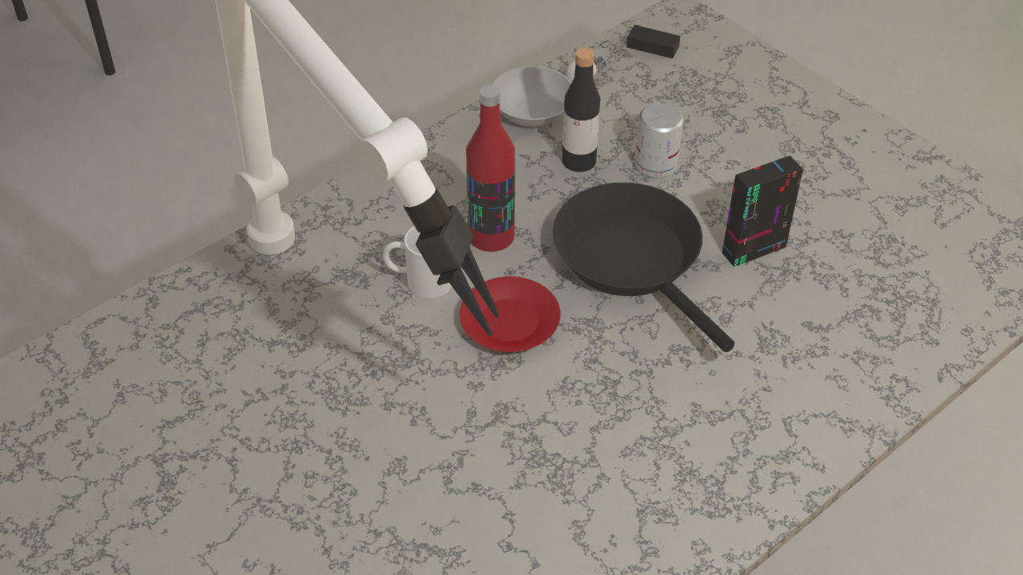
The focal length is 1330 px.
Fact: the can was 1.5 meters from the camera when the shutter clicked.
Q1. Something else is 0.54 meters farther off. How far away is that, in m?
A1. Going by the figure you gave, it's 2.04 meters.

